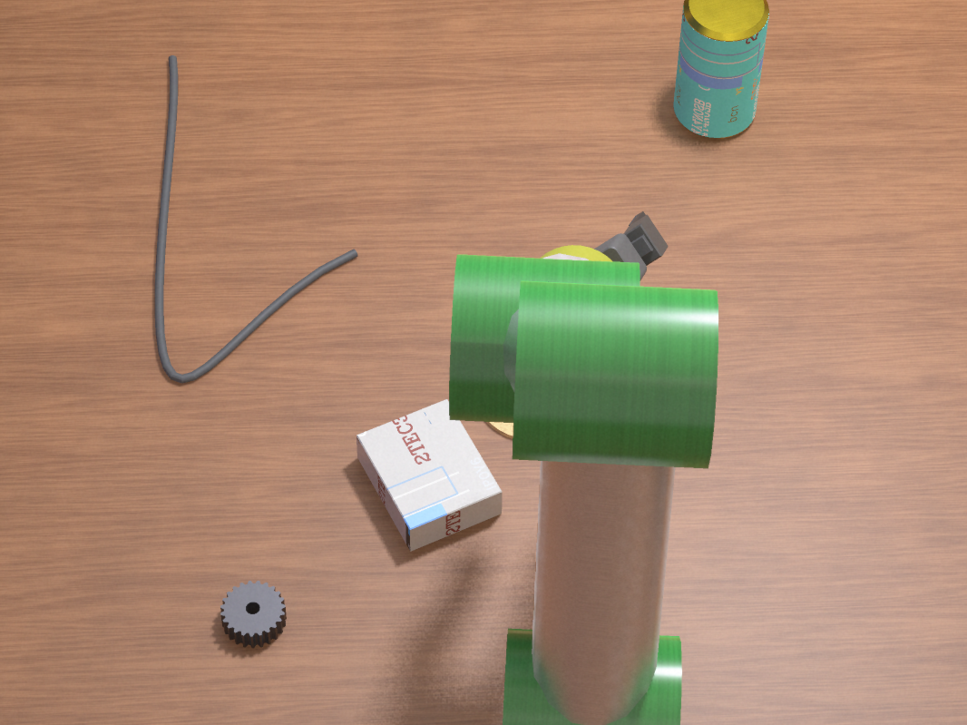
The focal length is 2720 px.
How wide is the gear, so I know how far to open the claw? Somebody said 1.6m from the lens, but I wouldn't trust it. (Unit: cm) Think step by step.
Distance from the camera ~ 187.1 cm
Edges: (221, 618), (285, 610)
Apparent size = sqrt((285 - 221)**2 + (618 - 610)**2) = 64 px
Physical size = distance from the camera * apparent size / focal length = 187.1 * 64 / 2720 = 4.4 cm
